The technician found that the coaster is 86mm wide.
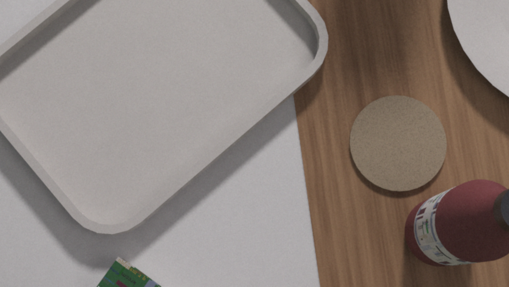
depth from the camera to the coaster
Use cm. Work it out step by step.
Physical size: about 8.6 cm (from the question)
Edge pixels: (363, 109), (432, 177)
Size in the image = sqrt((432 - 363)^2 + (177 - 109)^2) = 97 px
Focal length: about 900 px
Distance = focal length * physical size / size in the image = 900 * 8.6 / 97 = 79.8 cm
